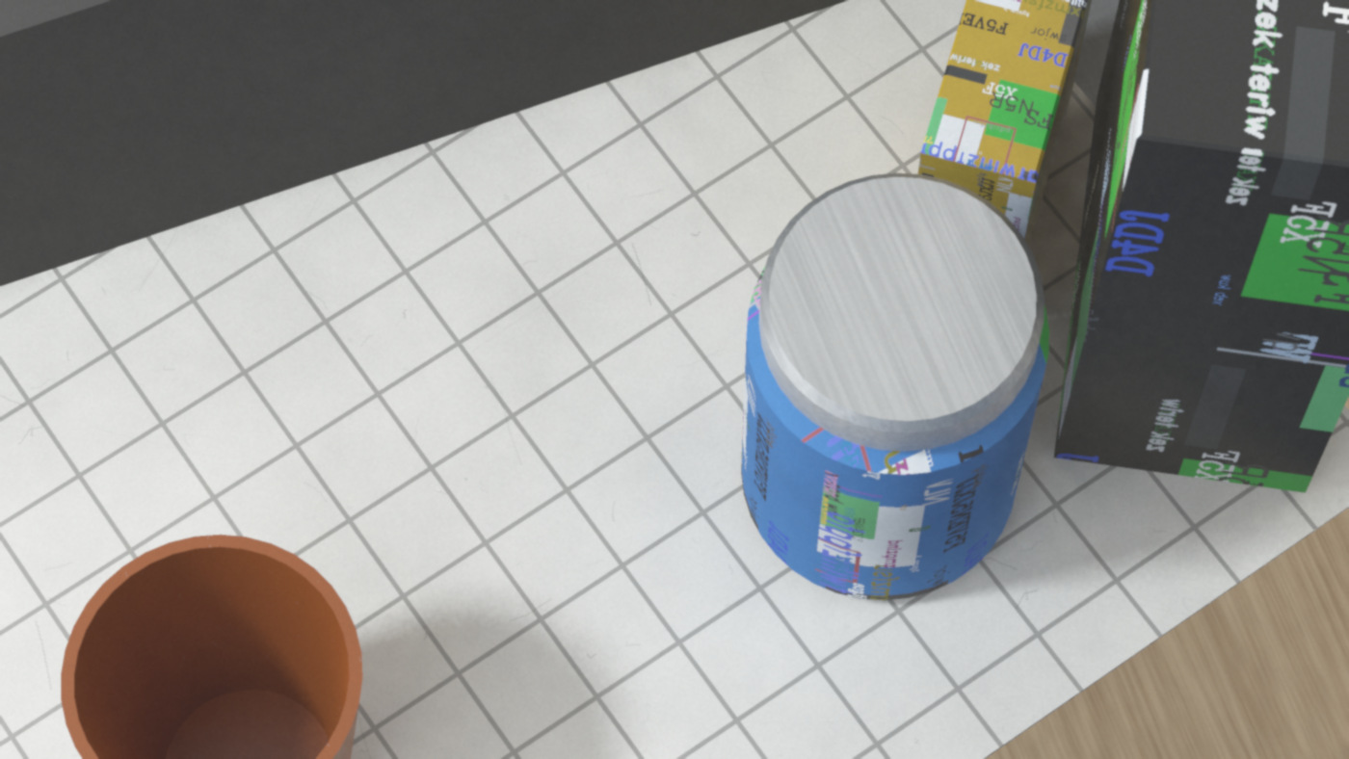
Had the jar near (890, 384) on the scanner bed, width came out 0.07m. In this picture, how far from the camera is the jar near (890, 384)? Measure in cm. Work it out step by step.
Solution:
Physical size = 7.0 cm (your figure)
Edges: (746, 352), (1032, 420)
Size in the image = √((1032 − 746)² + (420 − 352)²) = 294 px
Focal length ≈ 3580 px
Depth = focal length × physical size ÷ size in the image = 3580 × 7.0 ÷ 294 = 85.2 cm
